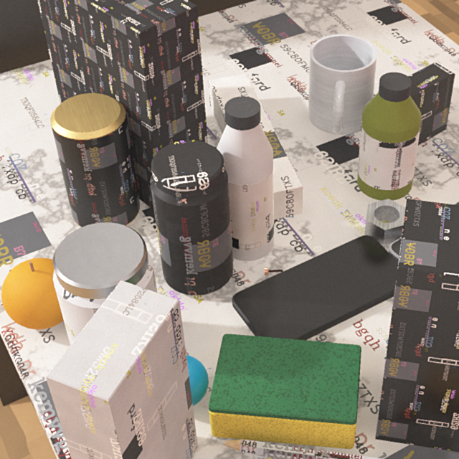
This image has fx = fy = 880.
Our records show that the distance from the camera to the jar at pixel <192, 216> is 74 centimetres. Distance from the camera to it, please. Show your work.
Depth ≈ 74.0 cm (given)
There's nothing to calculate: the depth is 74.0 cm.
